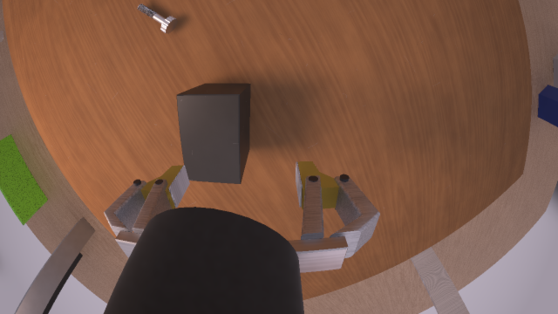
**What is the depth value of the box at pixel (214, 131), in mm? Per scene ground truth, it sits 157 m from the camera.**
157 m can't be right. It looks like about 157 millimetres.

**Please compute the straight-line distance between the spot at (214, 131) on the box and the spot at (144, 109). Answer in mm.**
137 millimetres.

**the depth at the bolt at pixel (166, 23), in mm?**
162 millimetres.

